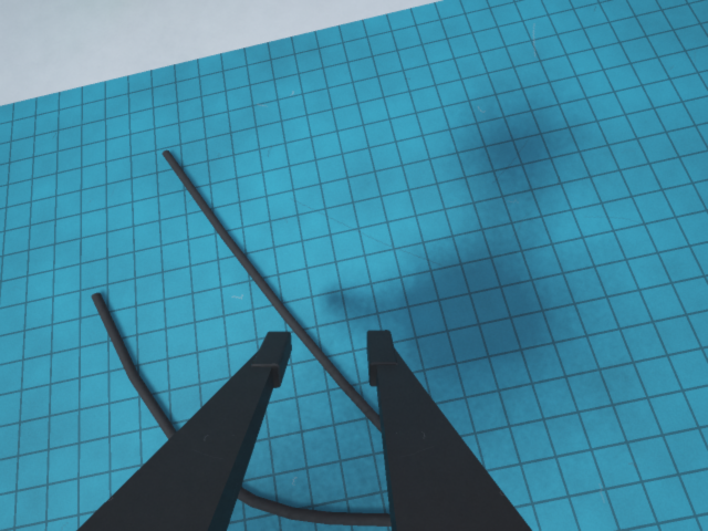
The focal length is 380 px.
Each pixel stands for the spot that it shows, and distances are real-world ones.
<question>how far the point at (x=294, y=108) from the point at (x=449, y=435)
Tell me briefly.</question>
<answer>21.6 centimetres or so.</answer>
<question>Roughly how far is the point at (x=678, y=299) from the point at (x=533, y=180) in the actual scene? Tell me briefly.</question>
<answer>That's roughly 9.3 centimetres.</answer>
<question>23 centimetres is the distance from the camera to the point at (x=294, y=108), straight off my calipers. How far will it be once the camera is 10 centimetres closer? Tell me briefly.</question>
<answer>That would be 13 centimetres.</answer>
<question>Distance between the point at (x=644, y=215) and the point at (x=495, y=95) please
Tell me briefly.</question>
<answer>Straight line: 10.1 centimetres.</answer>
